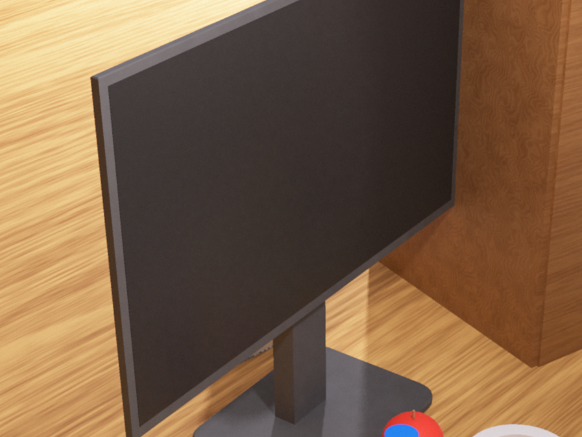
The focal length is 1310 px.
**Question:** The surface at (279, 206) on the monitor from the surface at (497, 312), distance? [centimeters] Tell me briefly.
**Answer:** roughly 38.1 cm

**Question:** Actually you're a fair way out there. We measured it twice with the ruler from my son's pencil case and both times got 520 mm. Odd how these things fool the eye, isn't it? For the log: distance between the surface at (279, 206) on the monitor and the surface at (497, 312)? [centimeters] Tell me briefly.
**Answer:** The answer is 52 cm.

